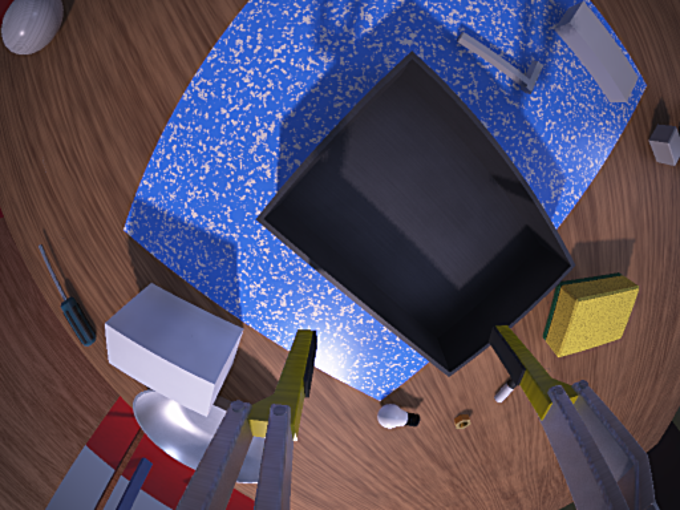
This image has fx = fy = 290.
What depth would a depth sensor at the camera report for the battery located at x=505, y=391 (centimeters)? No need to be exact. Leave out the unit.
24

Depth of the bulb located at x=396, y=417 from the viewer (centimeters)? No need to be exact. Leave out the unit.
23

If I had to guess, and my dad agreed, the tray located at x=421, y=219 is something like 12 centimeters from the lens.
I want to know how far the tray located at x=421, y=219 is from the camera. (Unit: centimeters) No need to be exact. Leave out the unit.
18

